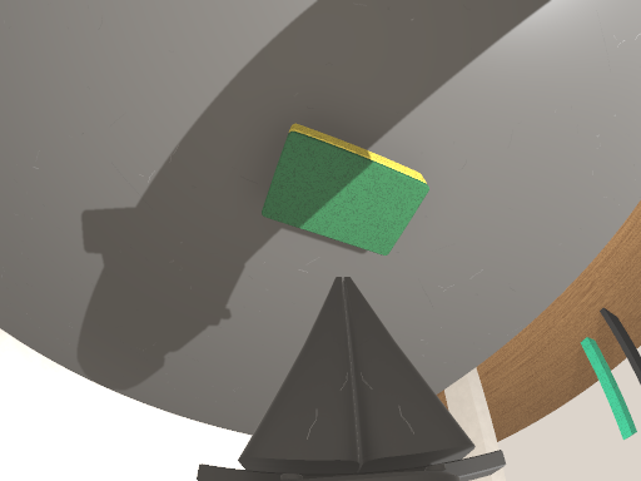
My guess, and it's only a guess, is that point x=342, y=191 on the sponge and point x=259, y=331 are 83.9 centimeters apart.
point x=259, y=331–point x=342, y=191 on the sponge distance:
22.4 centimeters.
